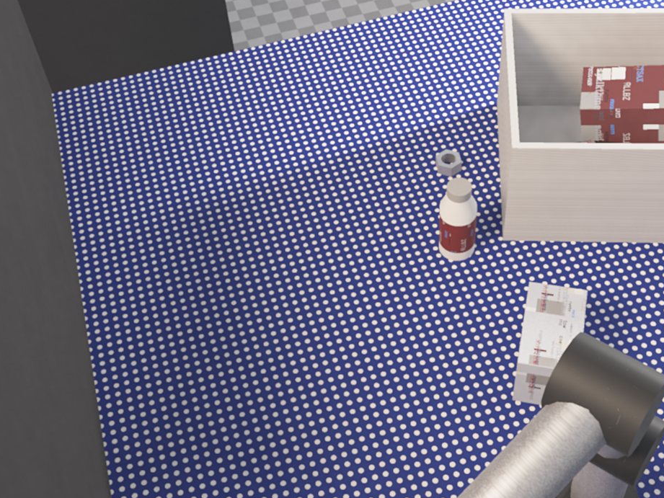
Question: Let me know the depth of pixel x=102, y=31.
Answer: about 2.231 m

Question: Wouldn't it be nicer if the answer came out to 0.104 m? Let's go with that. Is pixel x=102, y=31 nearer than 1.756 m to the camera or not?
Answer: no

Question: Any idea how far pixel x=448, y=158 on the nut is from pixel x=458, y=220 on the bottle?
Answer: about 0.189 m

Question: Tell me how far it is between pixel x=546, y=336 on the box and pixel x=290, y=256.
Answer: about 0.361 m

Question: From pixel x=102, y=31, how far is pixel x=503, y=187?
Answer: about 1.269 m

